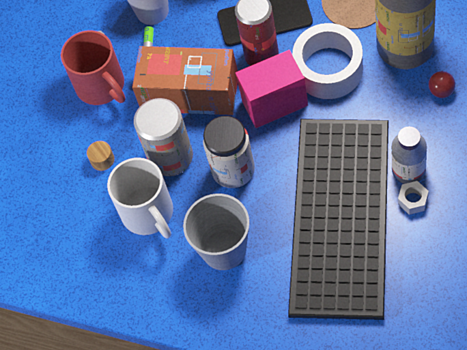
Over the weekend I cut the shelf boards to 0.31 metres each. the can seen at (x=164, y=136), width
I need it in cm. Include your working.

Distance ≈ 174.2 cm
Opposite edges: (141, 144), (186, 129)
Size in the image = √((186 − 141)² + (144 − 129)²) = 47 px
Focal length ≈ 1260 px
Actual size = distance × size in the image / focal length = 174.2 × 47 / 1260 = 6.5 cm
